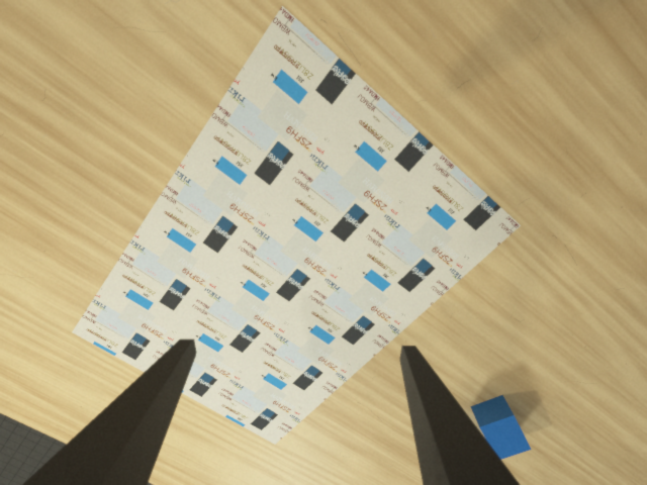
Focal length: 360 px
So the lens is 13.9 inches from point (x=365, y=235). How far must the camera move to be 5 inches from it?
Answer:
8.9 inches.
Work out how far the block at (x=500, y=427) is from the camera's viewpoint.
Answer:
16.4 inches.
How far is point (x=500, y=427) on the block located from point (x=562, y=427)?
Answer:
4.2 inches.
